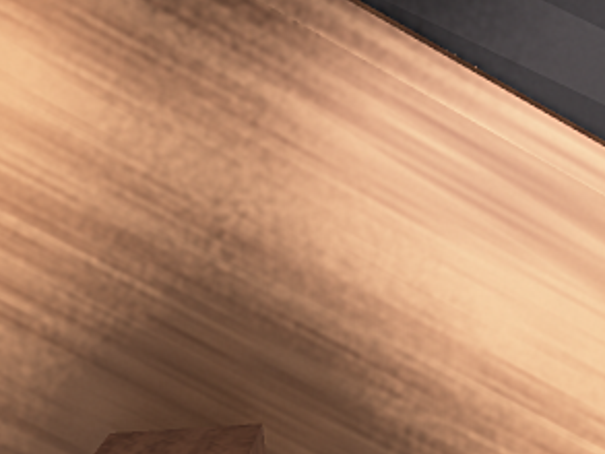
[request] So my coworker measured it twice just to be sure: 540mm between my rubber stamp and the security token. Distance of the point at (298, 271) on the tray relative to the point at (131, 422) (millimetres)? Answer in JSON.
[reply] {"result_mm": 43}
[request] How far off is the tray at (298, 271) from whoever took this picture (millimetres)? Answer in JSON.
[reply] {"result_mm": 163}
